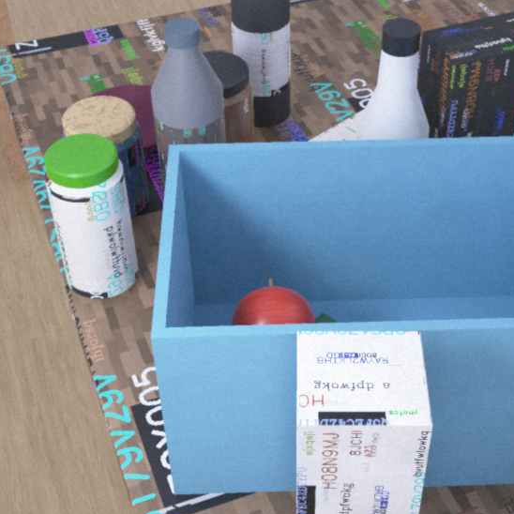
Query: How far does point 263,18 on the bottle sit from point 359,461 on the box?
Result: 55.1 cm
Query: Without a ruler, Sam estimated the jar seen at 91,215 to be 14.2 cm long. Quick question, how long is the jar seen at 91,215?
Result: 14.6 cm
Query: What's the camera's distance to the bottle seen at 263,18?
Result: 95.7 cm
